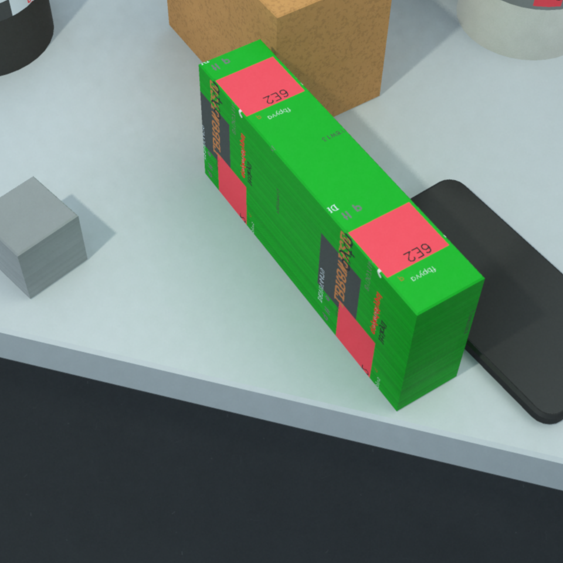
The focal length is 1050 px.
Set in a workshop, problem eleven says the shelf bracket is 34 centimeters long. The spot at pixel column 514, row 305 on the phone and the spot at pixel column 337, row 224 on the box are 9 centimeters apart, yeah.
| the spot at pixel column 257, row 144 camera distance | 38 centimeters |
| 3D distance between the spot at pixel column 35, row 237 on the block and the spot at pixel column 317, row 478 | 55 centimeters |
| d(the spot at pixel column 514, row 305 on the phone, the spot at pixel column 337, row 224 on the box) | 9 centimeters |
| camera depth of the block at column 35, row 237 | 39 centimeters |
